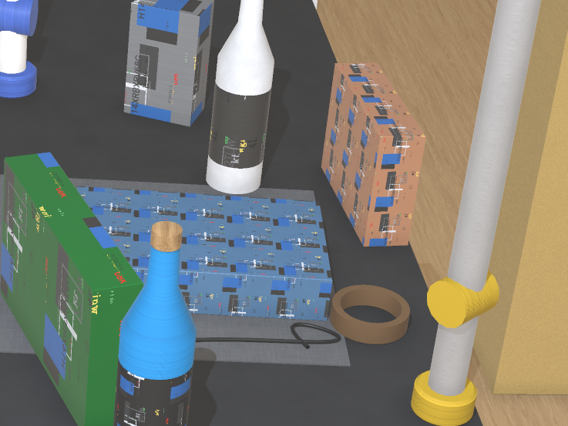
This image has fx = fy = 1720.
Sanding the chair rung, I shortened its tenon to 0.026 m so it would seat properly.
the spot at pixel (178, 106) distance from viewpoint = 2.51 m
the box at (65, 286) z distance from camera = 1.84 m
